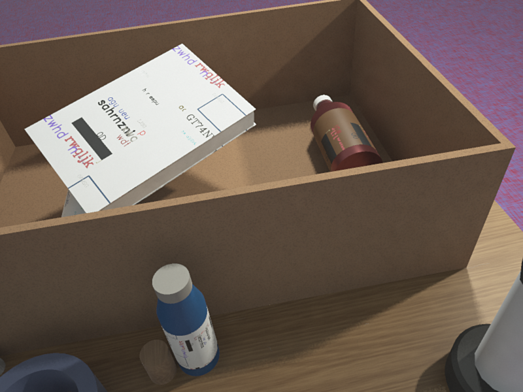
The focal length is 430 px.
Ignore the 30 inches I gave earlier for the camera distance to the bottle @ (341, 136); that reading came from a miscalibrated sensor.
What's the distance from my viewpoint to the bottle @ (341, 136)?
approx. 22.6 inches

